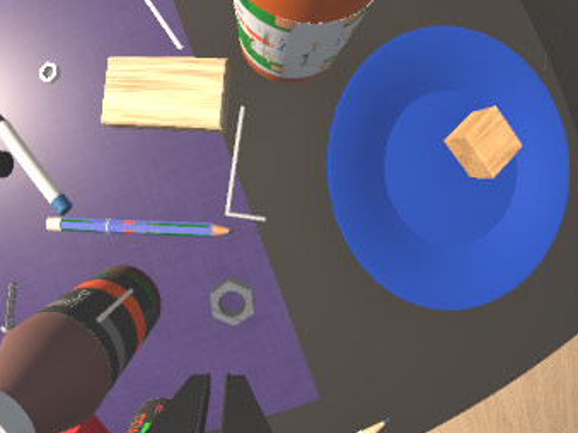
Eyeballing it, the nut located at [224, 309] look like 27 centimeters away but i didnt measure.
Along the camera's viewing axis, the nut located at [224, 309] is 24.5 centimeters out.
